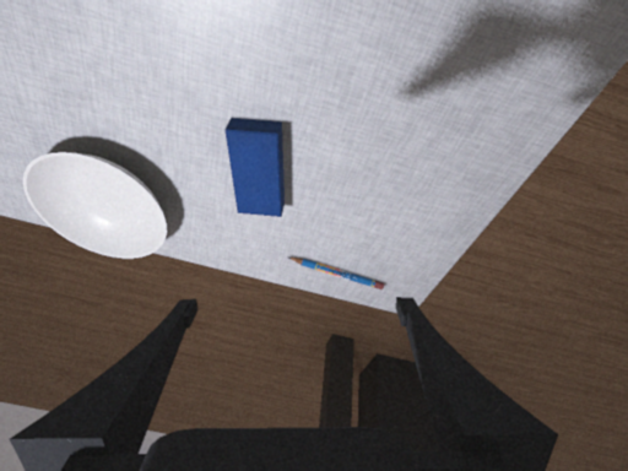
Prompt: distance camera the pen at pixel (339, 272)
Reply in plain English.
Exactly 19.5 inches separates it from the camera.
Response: The distance between the lens and the pen at pixel (339, 272) is 19.5 inches.

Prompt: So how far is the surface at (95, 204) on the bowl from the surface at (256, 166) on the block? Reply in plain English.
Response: The Euclidean distance from the surface at (95, 204) on the bowl to the surface at (256, 166) on the block measures 8.9 inches.

